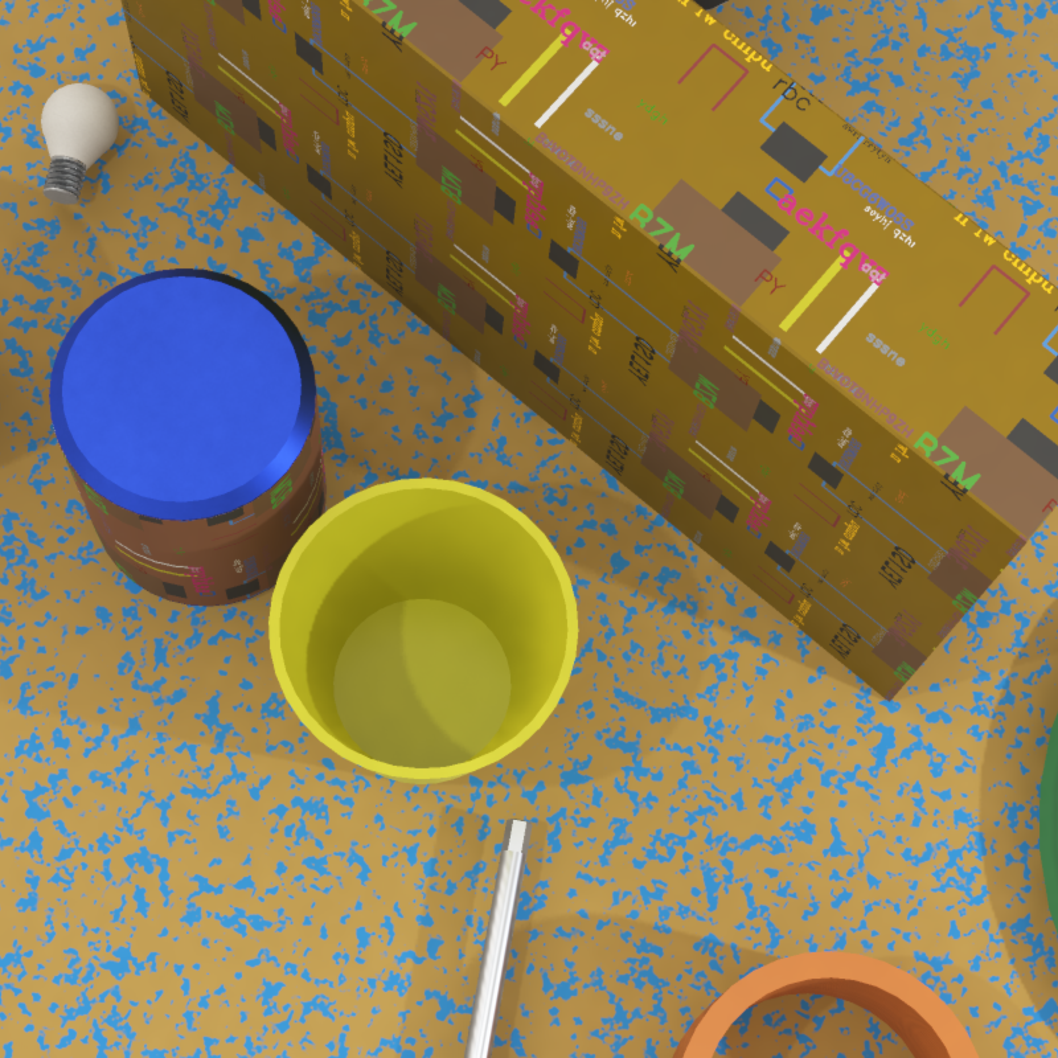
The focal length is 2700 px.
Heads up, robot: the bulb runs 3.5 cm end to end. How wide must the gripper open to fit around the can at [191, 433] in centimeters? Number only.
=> 7
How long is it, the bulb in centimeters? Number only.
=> 3.5
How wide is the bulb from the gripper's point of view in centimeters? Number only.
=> 2.1
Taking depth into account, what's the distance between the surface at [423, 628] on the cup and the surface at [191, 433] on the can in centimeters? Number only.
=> 12.7
